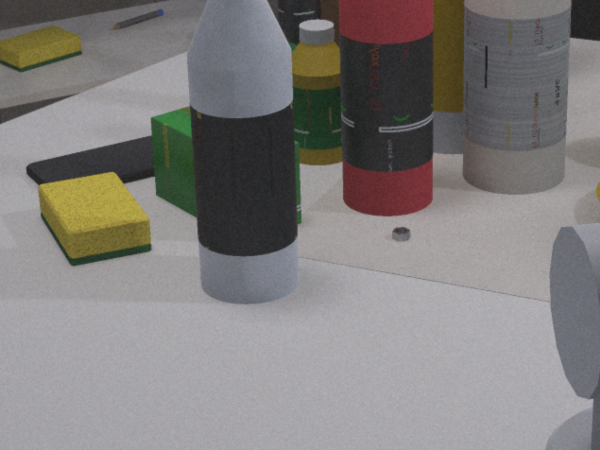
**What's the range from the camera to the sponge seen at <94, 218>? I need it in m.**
About 1.41m

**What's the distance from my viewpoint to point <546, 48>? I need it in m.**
About 1.45m

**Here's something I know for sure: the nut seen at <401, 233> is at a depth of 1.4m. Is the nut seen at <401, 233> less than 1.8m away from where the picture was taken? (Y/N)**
Y

